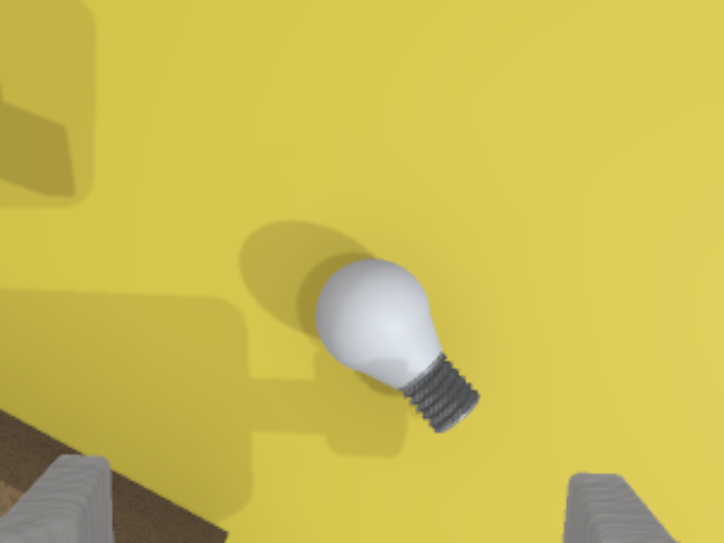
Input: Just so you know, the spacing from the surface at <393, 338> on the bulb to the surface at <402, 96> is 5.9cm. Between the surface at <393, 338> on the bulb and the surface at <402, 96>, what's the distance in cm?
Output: 5.9cm
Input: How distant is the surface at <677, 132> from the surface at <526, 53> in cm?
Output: 3.9cm
